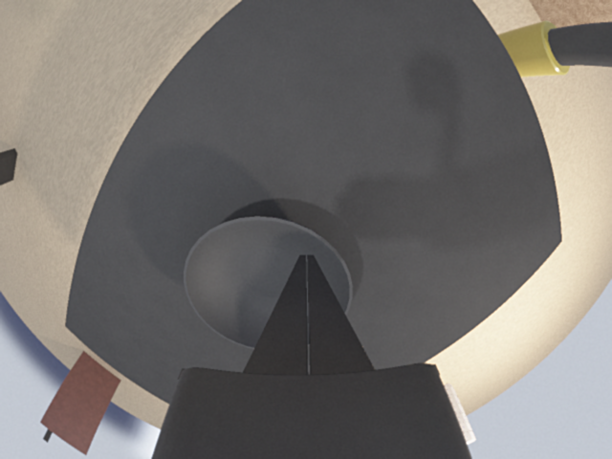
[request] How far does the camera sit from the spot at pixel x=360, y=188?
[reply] about 24.8 cm
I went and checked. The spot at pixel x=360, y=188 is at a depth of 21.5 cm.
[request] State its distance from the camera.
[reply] 21.5 cm
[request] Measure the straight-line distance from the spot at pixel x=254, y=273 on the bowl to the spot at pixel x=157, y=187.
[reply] about 13.7 cm
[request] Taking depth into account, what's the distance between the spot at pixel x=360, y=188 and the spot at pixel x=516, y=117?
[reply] about 21.6 cm
